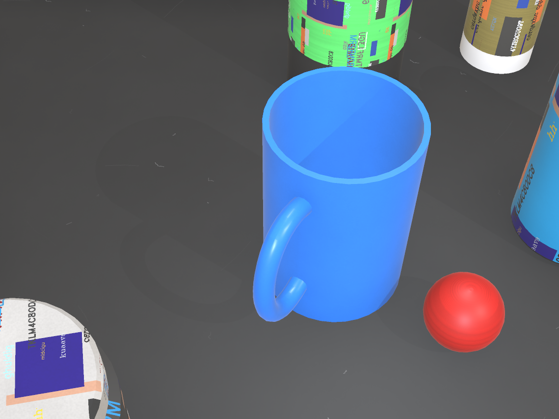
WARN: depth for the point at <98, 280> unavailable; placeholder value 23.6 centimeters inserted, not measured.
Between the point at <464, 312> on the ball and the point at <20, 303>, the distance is 20.3 centimeters.
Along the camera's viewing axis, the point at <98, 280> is 43.2 centimeters out.
